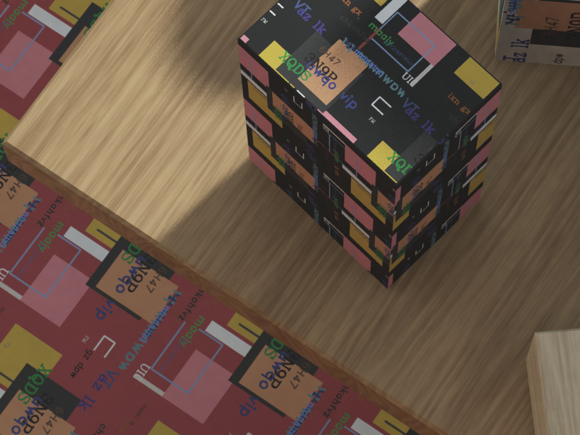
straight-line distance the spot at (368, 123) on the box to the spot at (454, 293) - 165 mm
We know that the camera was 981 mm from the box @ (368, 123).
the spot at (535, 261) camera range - 1125 mm
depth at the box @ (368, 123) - 981 mm
